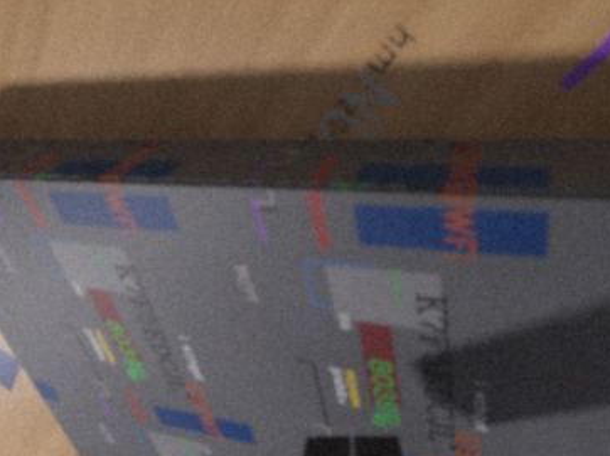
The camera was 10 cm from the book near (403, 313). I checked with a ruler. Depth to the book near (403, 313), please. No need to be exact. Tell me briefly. 10 cm.
